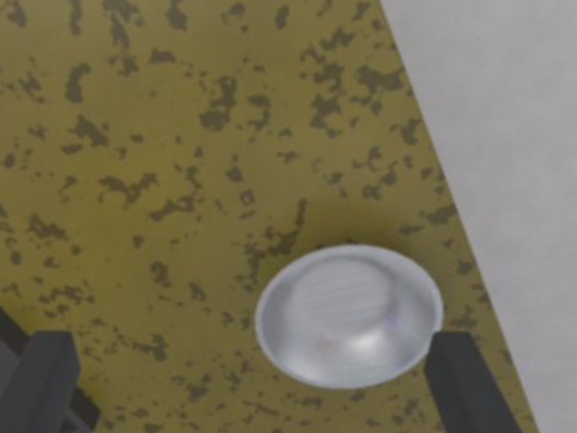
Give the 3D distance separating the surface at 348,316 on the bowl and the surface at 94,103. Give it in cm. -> 15.5
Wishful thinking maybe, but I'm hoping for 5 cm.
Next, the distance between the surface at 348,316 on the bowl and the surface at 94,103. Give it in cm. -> 15.5
